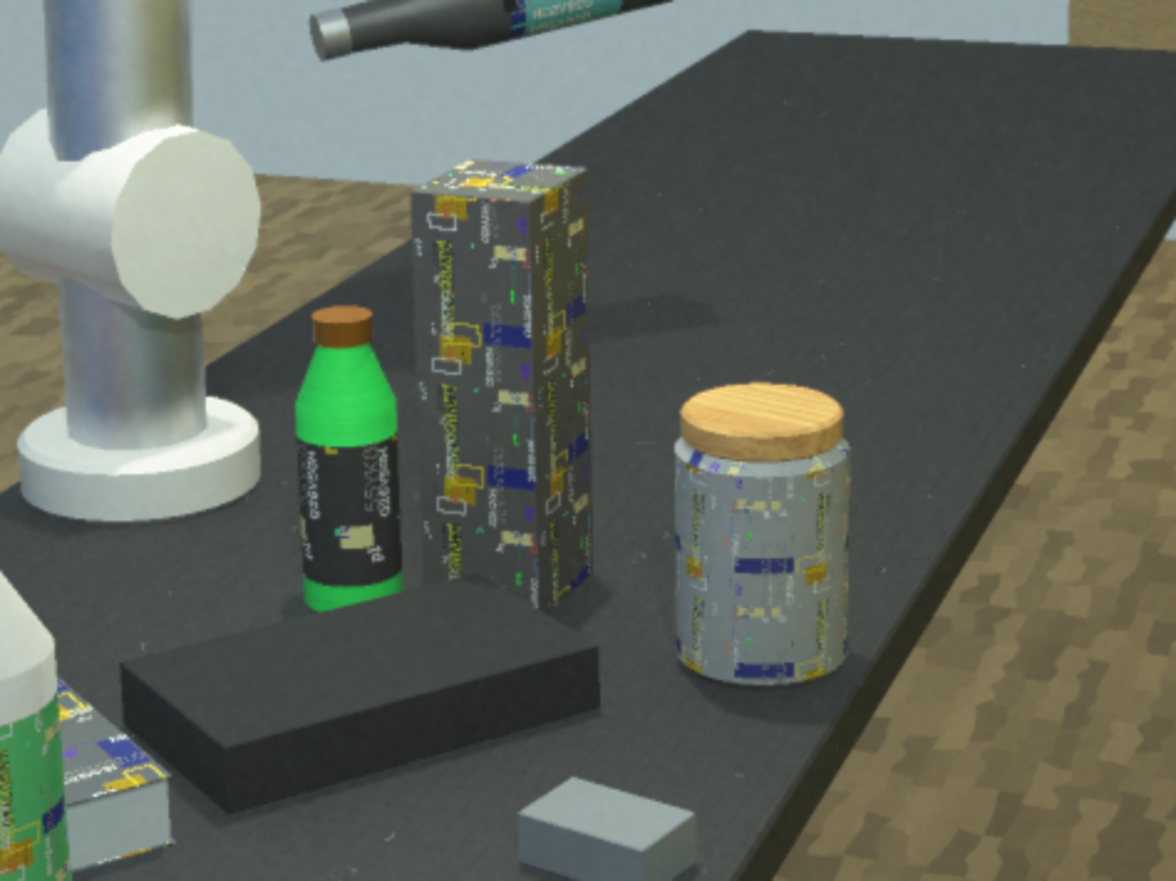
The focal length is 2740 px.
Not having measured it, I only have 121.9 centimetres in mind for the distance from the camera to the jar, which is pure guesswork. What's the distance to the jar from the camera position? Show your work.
Physical size ≈ 8.0 cm
Edges: (676, 537), (847, 537)
Size in the image = 847 - 676 = 171 px
Depth = focal length * physical size / size in the image = 2740 * 8.0 / 171 = 128.2 cm
